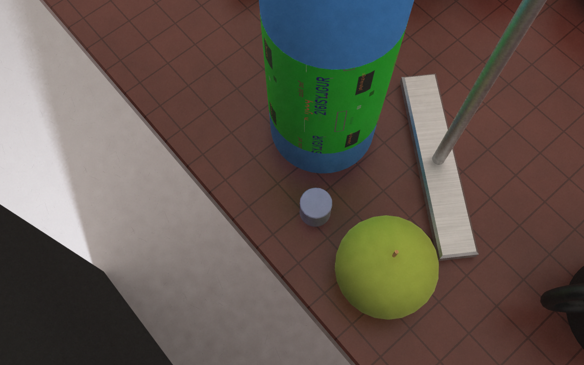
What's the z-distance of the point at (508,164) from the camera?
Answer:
About 45.6 centimeters.
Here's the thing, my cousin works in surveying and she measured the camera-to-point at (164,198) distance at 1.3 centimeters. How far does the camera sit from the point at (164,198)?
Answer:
I think there's been a mix-up: it looks like 129.8 centimeters, not 1.3 centimeters.
